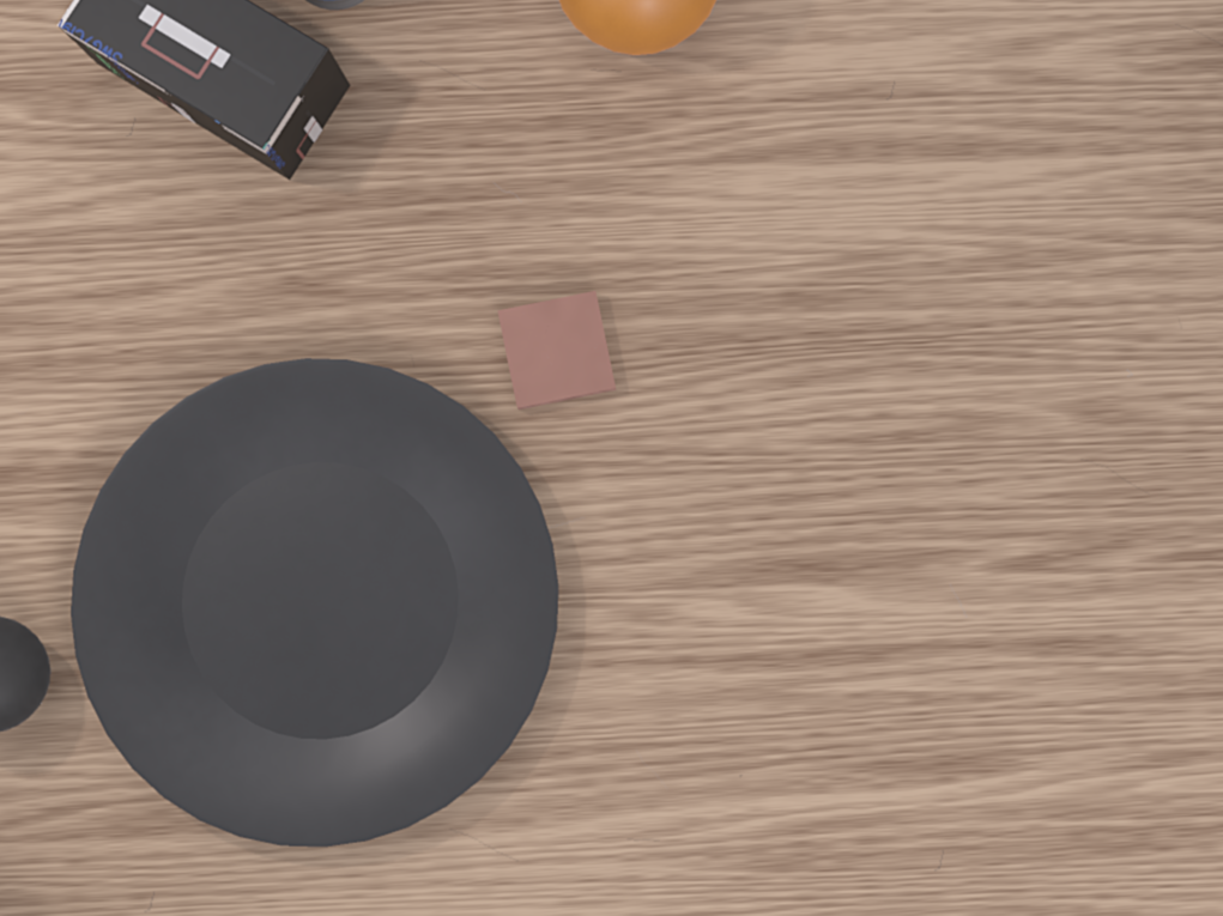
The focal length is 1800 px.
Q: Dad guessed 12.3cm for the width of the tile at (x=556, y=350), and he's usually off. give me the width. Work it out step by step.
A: Depth ~ 90.6 cm
Opposite edges: (508, 360), (604, 340)
Size in the image = sqrt((604 - 508)**2 + (360 - 340)**2) = 98 px
Real size = depth * size in the image / focal length = 90.6 * 98 / 1800 = 4.9 cm
